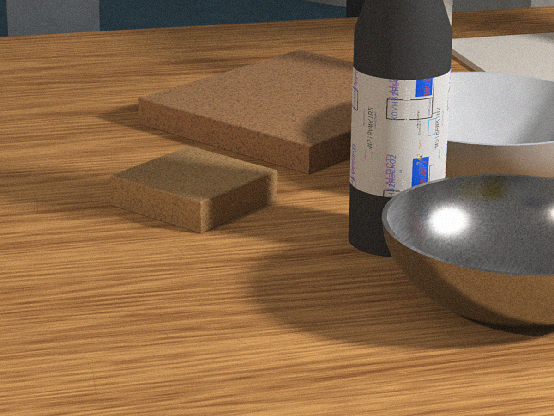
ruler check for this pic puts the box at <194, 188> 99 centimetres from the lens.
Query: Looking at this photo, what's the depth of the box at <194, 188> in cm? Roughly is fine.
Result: 99 centimetres
